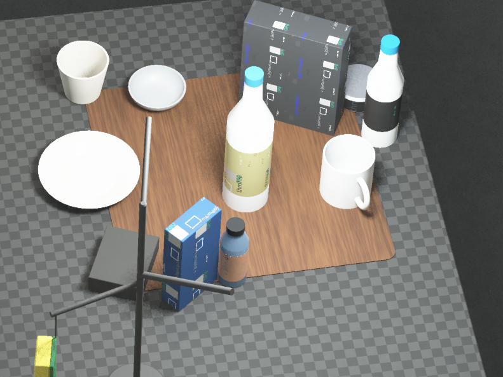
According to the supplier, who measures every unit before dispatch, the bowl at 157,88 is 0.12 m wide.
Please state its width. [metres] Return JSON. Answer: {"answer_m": 0.12}
